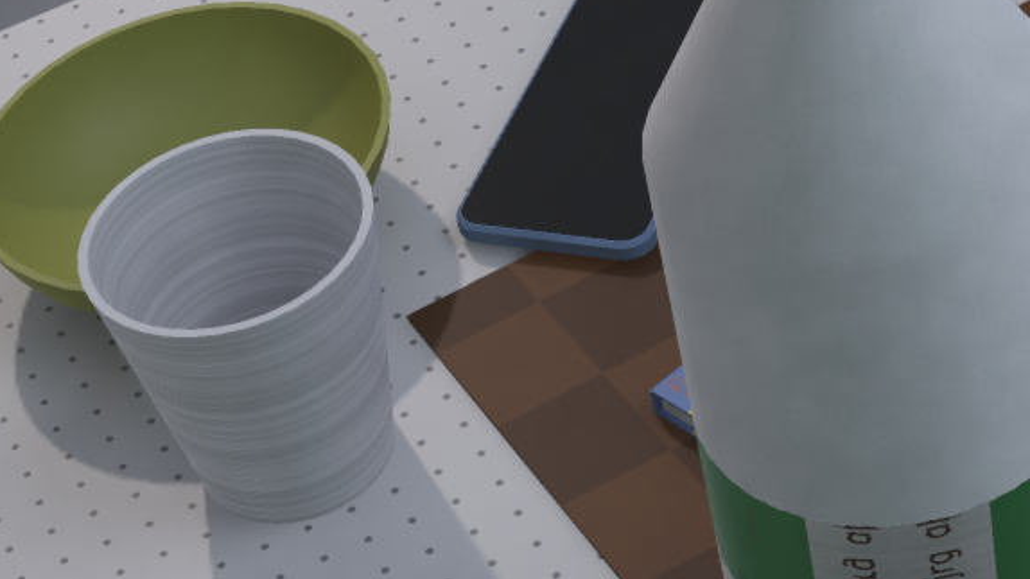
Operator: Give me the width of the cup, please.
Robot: 79 millimetres.
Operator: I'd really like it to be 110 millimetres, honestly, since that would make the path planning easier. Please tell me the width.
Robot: 79 millimetres.
